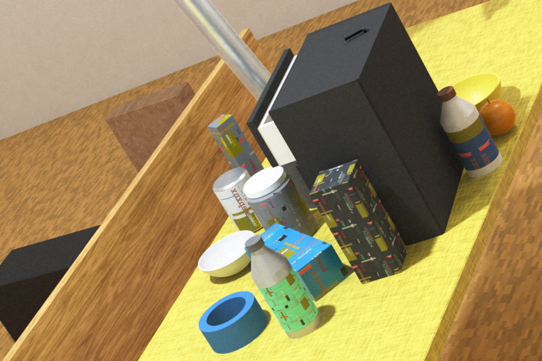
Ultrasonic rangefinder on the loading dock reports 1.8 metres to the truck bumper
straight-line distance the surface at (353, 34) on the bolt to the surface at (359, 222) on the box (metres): 0.33
